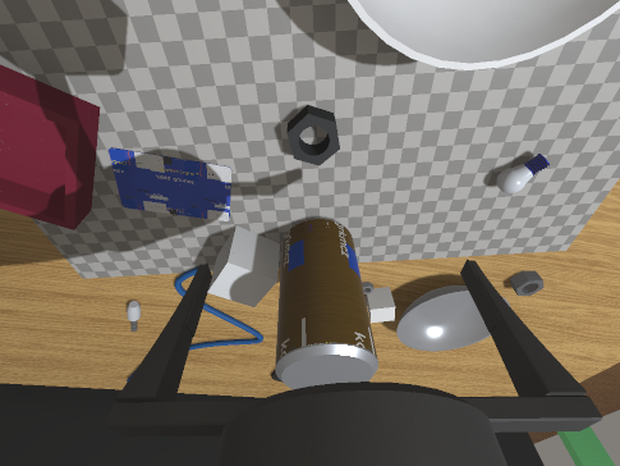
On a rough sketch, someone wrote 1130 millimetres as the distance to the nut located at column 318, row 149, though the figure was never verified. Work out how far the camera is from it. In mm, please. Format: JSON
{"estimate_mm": 208}

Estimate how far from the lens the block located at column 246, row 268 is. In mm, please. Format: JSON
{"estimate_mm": 237}

